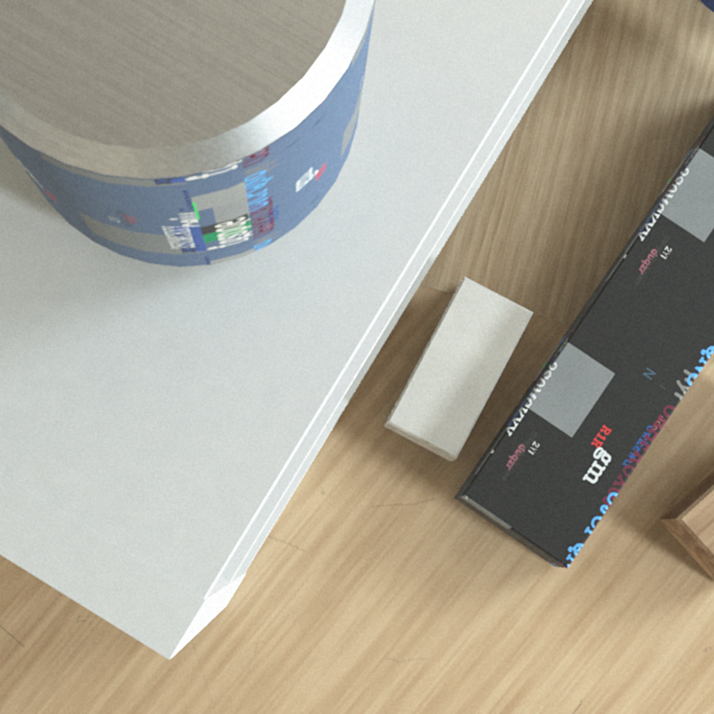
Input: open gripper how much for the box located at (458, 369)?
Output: 2.9 cm
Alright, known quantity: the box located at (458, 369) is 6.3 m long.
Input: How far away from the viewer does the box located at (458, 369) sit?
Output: 72.6 cm
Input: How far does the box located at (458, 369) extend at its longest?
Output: I think there's been a mix-up: it looks like 6.3 cm, not 6.3 m.
